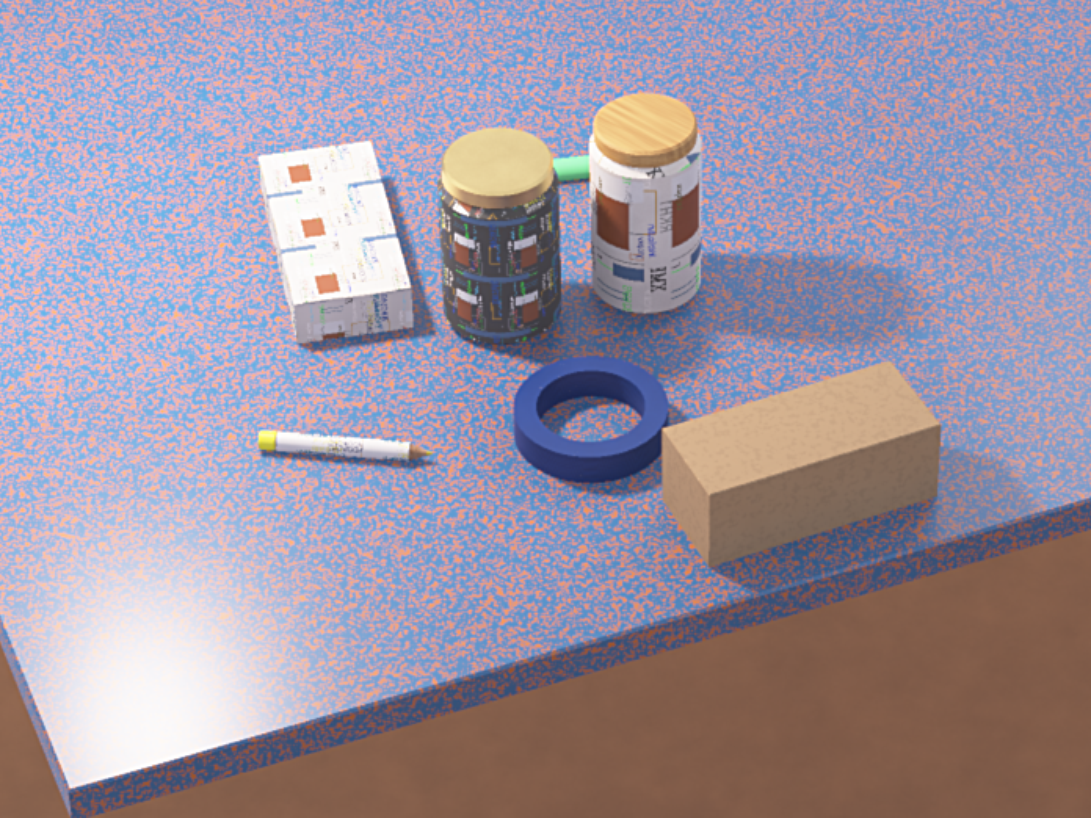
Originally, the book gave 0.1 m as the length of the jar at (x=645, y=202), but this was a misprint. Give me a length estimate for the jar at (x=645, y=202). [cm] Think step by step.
Distance from the camera ~ 275.8 cm
Endpoints: (645, 94), (645, 314)
Apparent size = 314 - 94 = 220 px
Focal length ~ 3860 px
True size = distance from the camera * apparent size / focal length = 275.8 * 220 / 3860 = 15.7 cm
